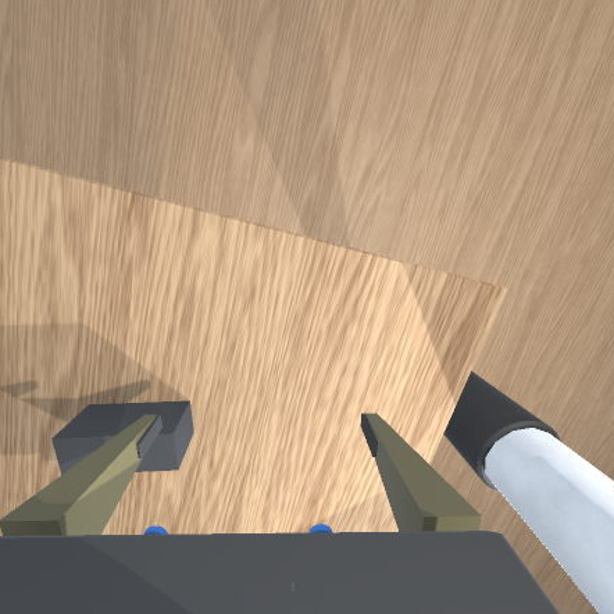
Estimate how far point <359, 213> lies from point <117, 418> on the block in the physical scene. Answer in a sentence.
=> In the real scene, point <117, 418> on the block and point <359, 213> are separated by 988 millimetres, point to point.
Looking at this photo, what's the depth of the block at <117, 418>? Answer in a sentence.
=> Relative to the camera, the block at <117, 418> sits at a depth of 256 millimetres.
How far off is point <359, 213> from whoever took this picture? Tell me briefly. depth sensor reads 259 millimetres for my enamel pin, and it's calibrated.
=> Along the camera's viewing axis, point <359, 213> is 1073 millimetres out.
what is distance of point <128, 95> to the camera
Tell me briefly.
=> Along the camera's viewing axis, point <128, 95> is 912 millimetres out.
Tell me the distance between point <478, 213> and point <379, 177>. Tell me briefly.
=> As the crow flies, point <478, 213> to point <379, 177> is 388 millimetres.
